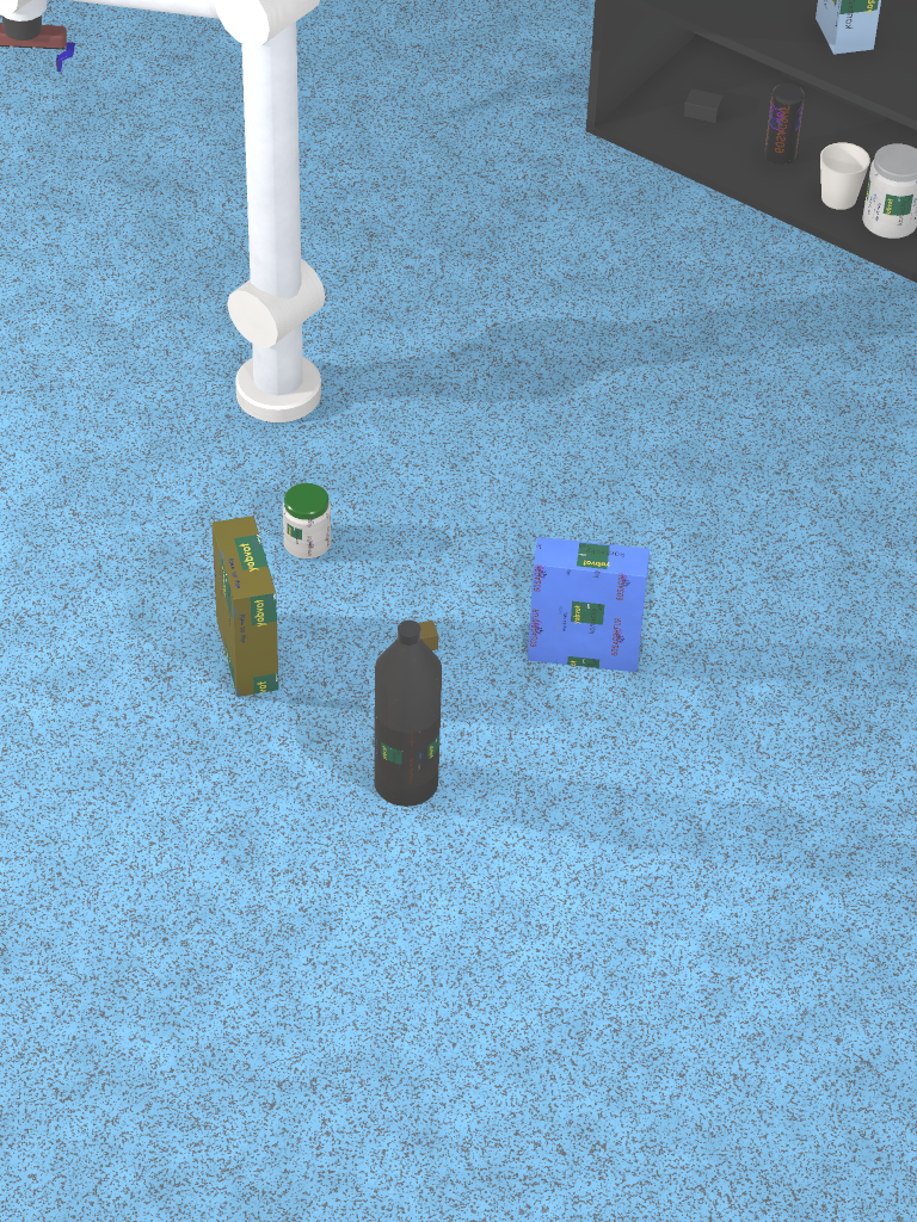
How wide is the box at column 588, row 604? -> Somewhere near 0.16 meters.
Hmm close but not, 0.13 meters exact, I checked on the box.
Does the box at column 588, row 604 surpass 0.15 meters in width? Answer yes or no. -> no
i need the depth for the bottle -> That's 3.31 meters.
